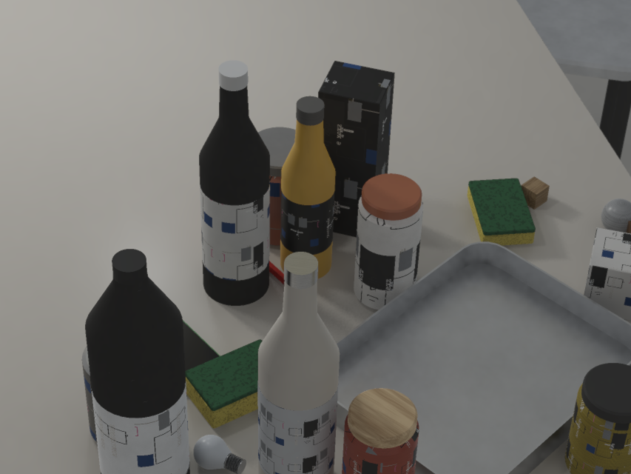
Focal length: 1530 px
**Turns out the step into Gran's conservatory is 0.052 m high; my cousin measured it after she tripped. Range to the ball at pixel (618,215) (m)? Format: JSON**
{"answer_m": 1.81}

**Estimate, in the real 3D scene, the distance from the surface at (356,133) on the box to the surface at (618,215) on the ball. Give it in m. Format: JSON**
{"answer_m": 0.34}

